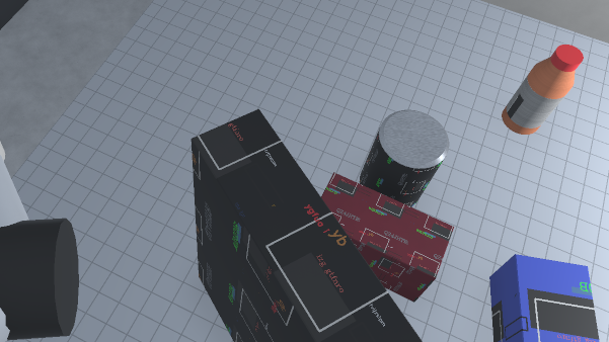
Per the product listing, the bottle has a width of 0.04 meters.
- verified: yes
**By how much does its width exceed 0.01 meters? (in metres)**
It works out to 0.03 meters.

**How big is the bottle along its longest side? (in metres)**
0.109 meters.

